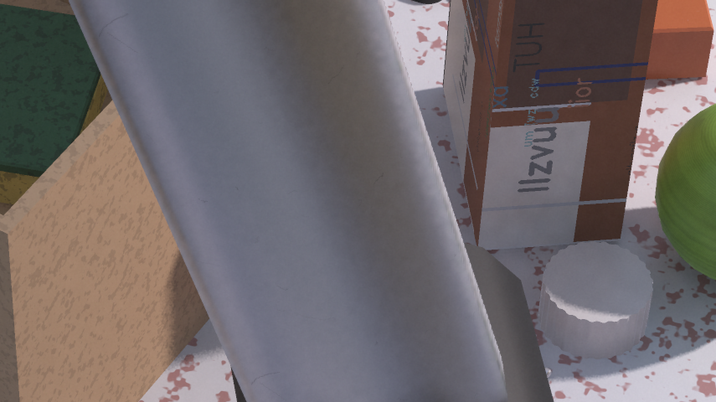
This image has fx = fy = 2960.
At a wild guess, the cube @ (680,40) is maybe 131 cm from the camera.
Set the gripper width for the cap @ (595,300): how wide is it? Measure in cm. Just about 4 cm.
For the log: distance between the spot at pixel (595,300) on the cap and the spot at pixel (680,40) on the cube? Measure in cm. The distance is about 16 cm.
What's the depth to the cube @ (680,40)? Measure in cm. 130 cm.
